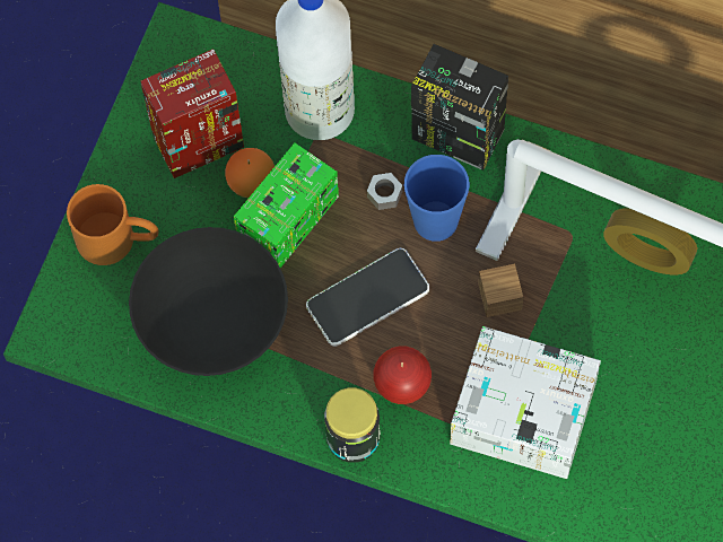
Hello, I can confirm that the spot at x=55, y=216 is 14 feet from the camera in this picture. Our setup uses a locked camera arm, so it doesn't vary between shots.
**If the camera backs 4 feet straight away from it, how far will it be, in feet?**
18 feet

